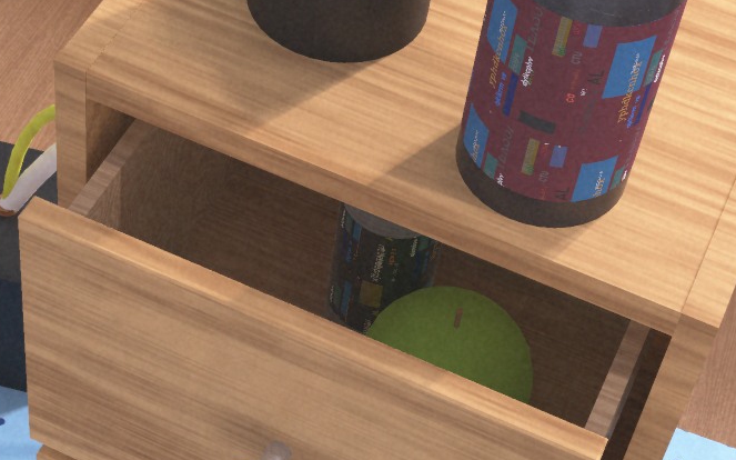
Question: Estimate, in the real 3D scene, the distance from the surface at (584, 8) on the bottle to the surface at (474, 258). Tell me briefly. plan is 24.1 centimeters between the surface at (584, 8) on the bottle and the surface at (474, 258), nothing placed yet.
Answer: The distance is about 28.8 centimeters.

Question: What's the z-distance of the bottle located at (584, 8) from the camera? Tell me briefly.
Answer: About 58.5 centimeters.

